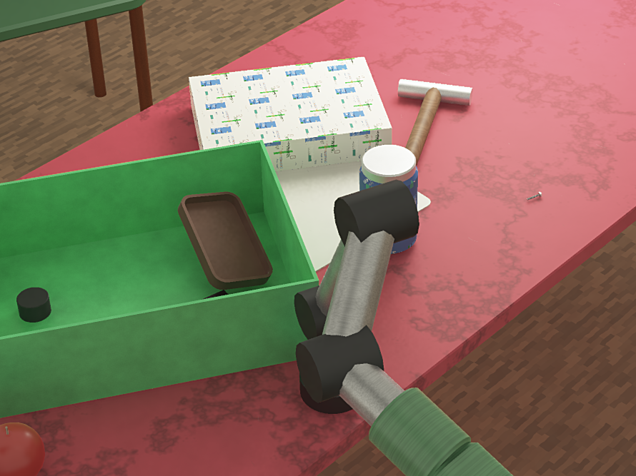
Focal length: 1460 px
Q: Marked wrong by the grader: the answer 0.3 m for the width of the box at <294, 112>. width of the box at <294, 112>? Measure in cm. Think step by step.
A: Distance from the camera ≈ 210.4 cm
Edge pixels: (196, 128), (383, 106)
Apparent size = √((383 − 196)² + (128 − 106)²) = 188 px
Actual size = distance from the camera × apparent size / focal length = 210.4 × 188 / 1460 = 27.1 cm
